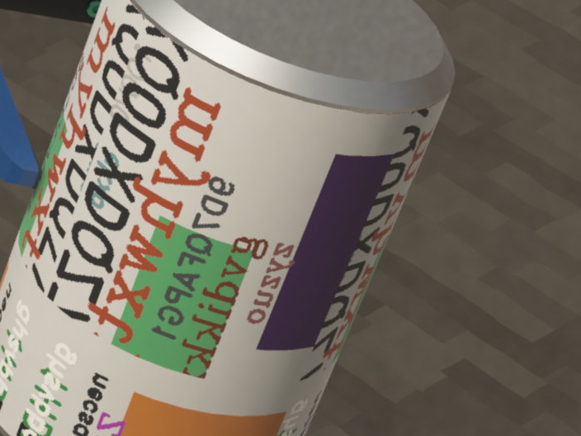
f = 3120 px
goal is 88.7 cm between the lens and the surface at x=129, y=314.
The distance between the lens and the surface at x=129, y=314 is 63.9 cm.
